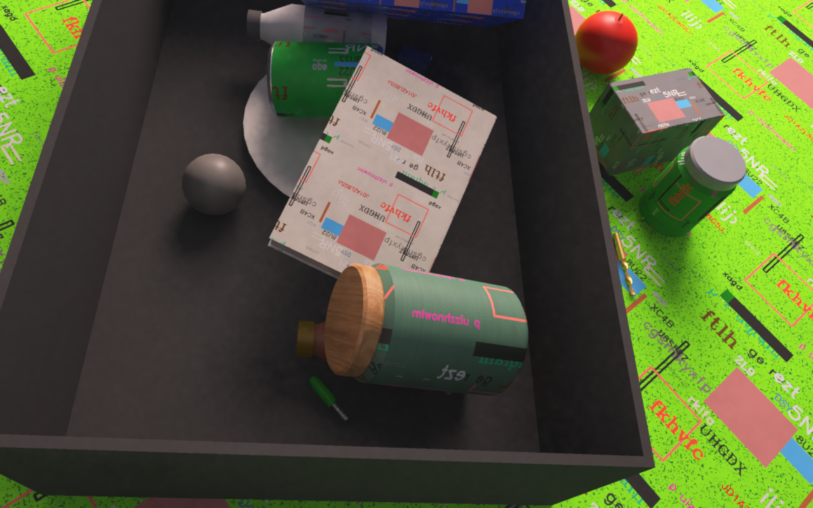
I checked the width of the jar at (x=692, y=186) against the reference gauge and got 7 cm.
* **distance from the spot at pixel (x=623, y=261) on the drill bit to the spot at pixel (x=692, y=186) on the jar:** 12 cm
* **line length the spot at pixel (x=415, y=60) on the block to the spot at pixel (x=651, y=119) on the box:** 30 cm
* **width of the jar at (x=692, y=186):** 7 cm
